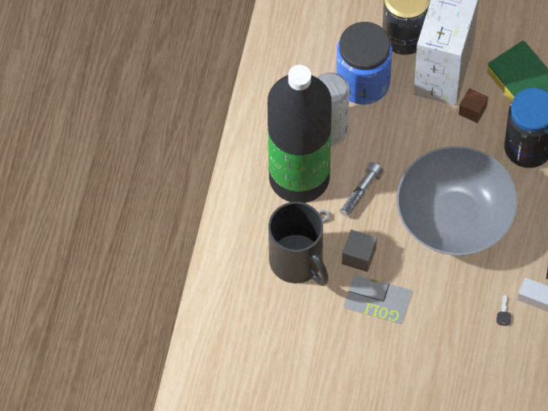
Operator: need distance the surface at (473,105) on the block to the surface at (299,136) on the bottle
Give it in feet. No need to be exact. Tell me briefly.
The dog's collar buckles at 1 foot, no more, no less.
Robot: approx 1 foot
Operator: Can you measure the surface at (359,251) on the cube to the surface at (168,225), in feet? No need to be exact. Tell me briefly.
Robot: 3 feet
